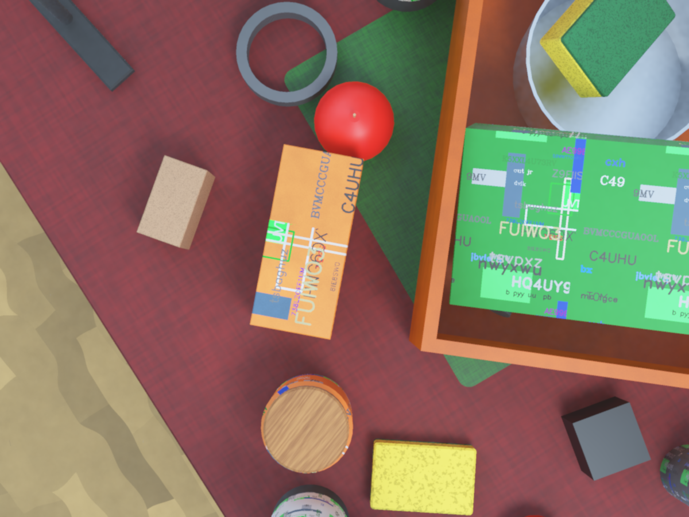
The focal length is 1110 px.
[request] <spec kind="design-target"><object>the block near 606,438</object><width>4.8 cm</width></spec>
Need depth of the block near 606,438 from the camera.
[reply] Maybe 101.5 cm.
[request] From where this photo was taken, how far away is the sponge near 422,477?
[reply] Somewhere near 104 cm.
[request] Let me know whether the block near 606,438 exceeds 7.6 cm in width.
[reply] No.
